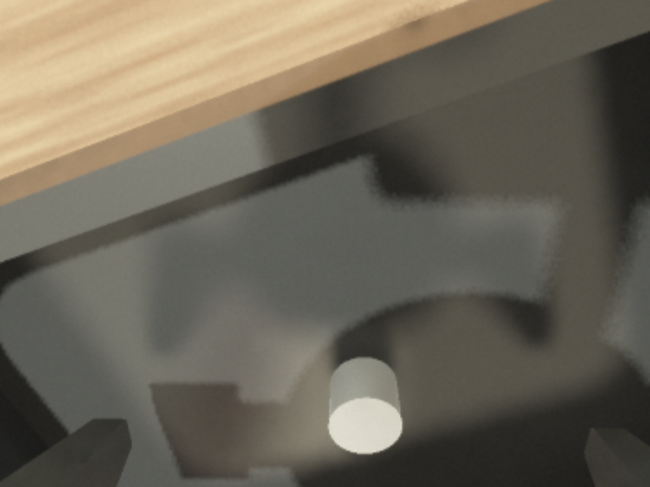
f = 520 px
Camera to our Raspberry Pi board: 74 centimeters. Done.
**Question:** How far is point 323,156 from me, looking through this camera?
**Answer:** 9.8 centimeters.

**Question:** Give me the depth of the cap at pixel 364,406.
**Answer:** 10.5 centimeters.

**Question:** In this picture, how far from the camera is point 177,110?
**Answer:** 9.8 centimeters.

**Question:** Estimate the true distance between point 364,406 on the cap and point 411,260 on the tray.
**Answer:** 3.1 centimeters.

